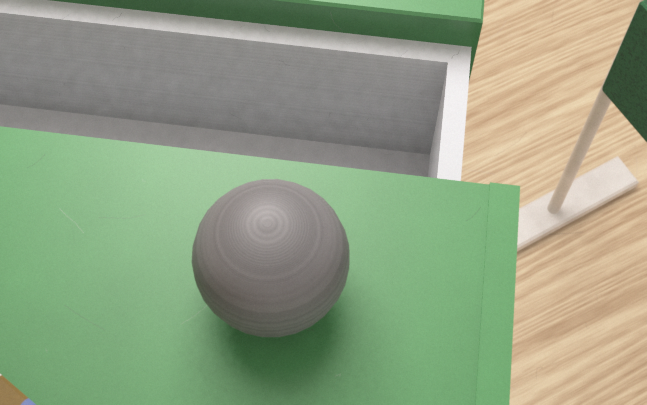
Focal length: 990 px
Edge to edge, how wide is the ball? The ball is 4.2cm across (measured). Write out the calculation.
True size = 4.2 cm (from the question)
No estimate is needed, so the answer is 4.2 cm.
